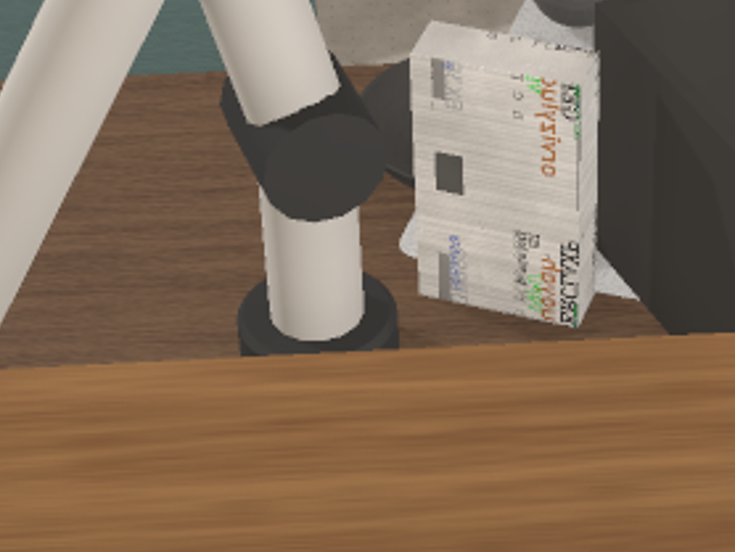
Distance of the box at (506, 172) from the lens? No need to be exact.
I'd say 5ft.
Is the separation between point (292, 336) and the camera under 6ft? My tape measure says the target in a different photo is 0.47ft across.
Yep.
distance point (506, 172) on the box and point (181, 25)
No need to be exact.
About 6ft apart.
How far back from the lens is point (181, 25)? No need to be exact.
10ft from the camera.
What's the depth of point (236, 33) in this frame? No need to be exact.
4ft.
